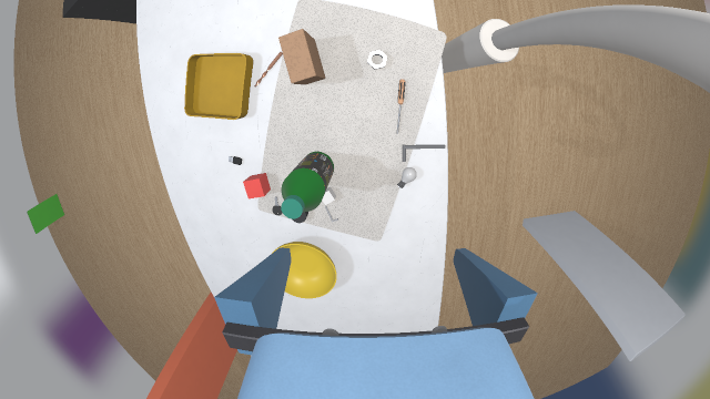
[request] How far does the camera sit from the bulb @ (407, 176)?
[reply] Measured from the camera, the bulb @ (407, 176) is 19.3 inches away.
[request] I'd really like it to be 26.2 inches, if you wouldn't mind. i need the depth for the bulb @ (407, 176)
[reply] The bulb @ (407, 176) is at a depth of 19.3 inches.
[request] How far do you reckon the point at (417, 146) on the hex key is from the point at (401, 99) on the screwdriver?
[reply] Taking depth into account, the point at (417, 146) on the hex key and the point at (401, 99) on the screwdriver are 3.8 inches apart.
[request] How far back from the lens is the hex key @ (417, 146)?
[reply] The scene depth at the hex key @ (417, 146) is 19.1 inches.
